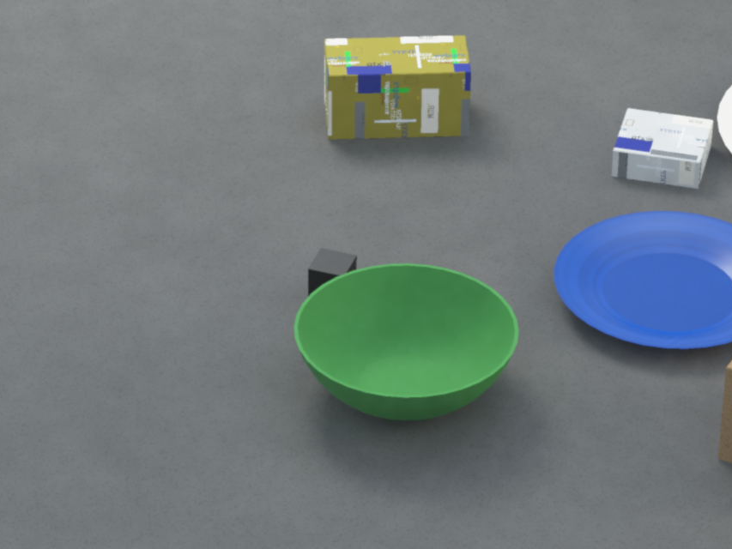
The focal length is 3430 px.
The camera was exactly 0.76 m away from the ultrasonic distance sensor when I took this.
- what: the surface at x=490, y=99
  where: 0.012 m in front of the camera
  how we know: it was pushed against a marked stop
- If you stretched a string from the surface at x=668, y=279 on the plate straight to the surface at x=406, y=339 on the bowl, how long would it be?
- The distance is about 0.25 m.
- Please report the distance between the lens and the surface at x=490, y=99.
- That 0.012 m doesn't fit this picture. I'd estimate 3.2 m.
